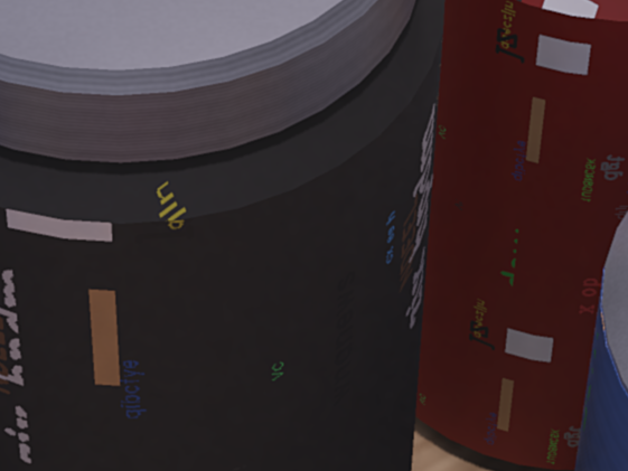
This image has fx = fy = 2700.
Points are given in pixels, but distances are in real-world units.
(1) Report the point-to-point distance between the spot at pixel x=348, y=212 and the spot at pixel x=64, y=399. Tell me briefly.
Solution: Estimated: 4.4 cm.
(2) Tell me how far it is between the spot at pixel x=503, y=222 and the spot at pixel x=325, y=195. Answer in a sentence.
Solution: It's about 8.9 cm.
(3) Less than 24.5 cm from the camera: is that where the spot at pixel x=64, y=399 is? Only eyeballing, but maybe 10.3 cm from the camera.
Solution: no
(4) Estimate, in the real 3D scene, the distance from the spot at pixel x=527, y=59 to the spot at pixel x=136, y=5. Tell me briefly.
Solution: Estimated: 8.8 cm.
